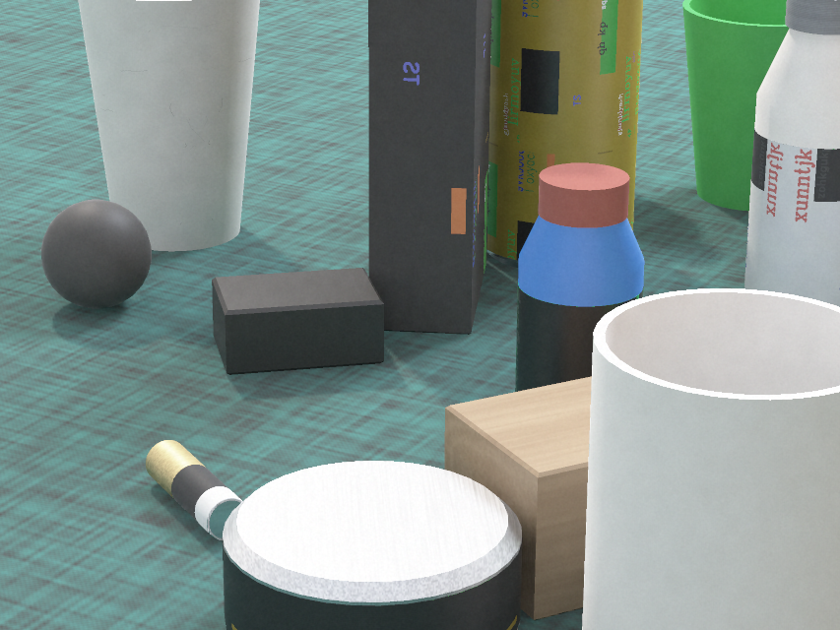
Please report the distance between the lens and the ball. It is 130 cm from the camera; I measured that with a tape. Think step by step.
Distance from the camera ~ 130.0 cm (from the question)
There's nothing to calculate: the depth is 130.0 cm.
